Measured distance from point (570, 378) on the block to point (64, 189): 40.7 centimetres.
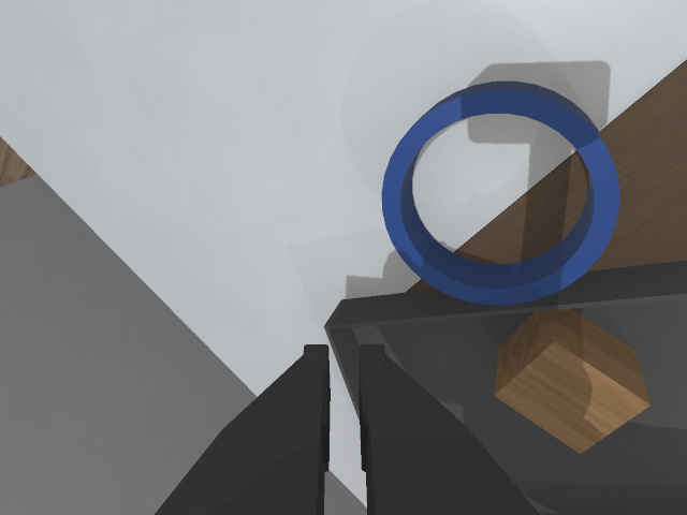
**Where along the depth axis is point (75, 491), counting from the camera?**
around 70.8 centimetres

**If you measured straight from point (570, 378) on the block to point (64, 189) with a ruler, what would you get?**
40.7 centimetres

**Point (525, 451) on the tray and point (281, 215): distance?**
around 25.2 centimetres

